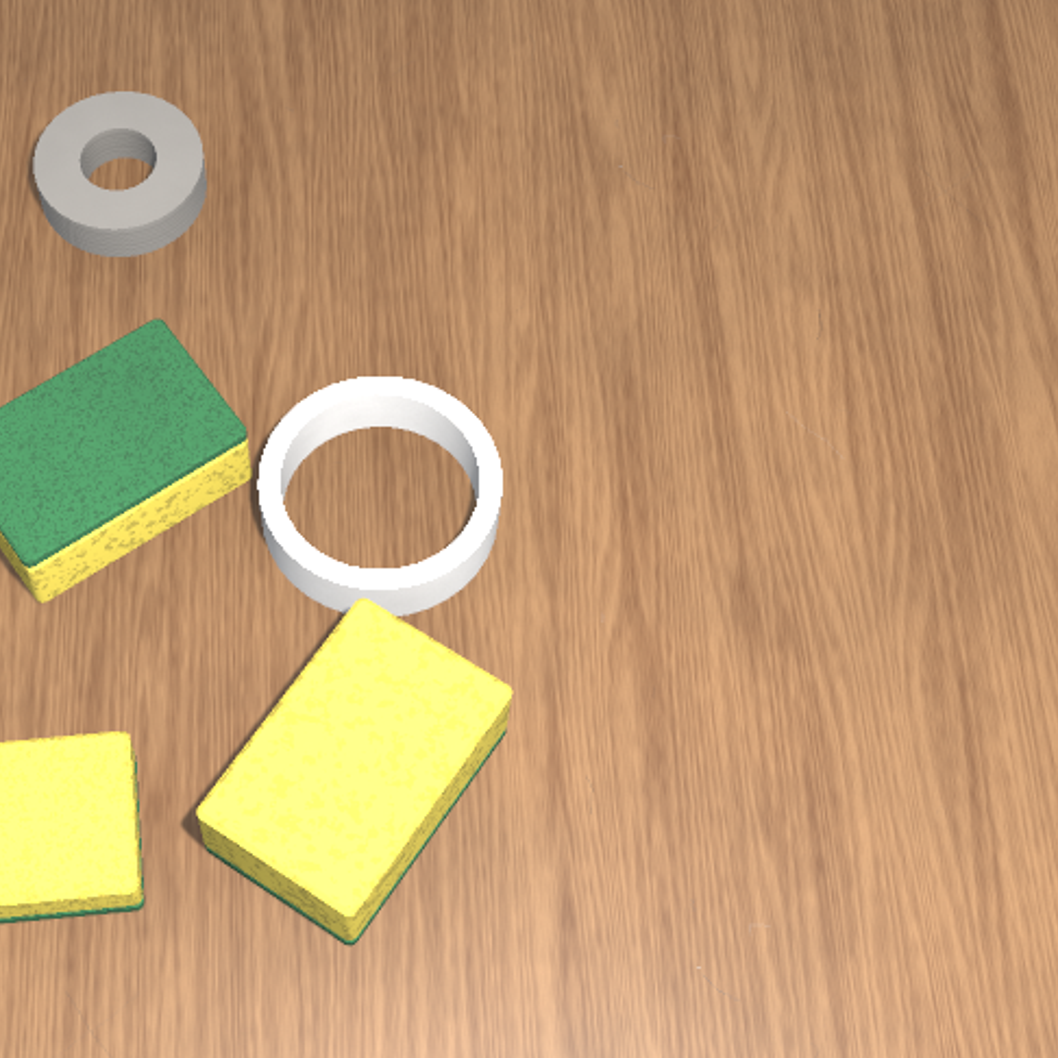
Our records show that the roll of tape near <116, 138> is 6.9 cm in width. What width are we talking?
6.9 cm
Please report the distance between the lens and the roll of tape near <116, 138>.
It's 81.6 cm away.
